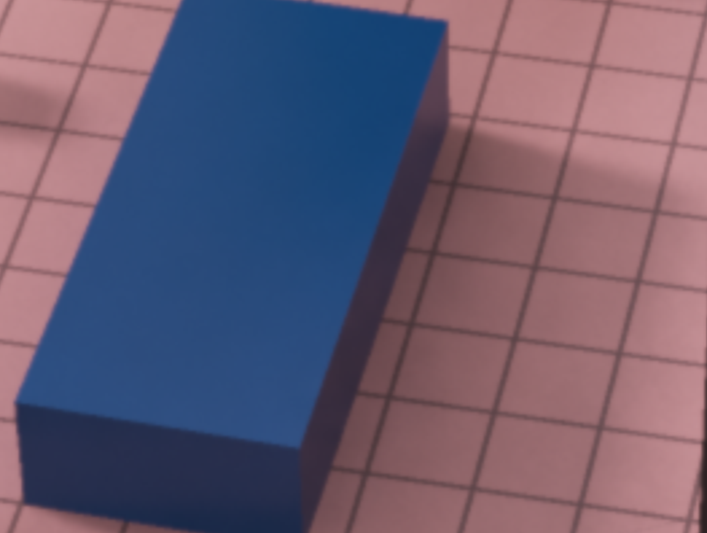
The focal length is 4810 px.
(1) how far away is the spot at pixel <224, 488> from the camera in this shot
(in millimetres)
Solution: 487 millimeters.
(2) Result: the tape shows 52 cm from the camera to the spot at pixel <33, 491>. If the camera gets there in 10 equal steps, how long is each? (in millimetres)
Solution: 52 millimeters.
